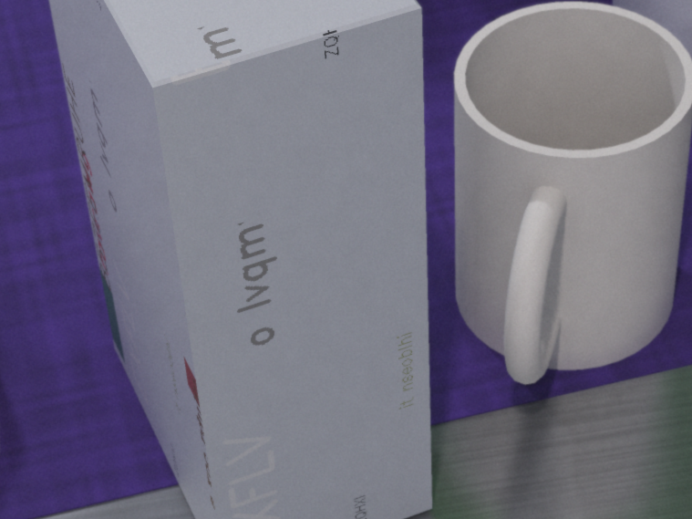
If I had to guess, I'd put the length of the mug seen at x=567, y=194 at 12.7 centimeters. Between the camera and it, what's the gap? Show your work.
Actual size ≈ 10.6 cm
Endpoints: (575, 2), (575, 368)
Size in pixels = 368 − 2 = 366 px
Focal length ≈ 2040 px
Depth = focal length × actual size / size in pixels = 2040 × 10.6 / 366 = 59.1 cm
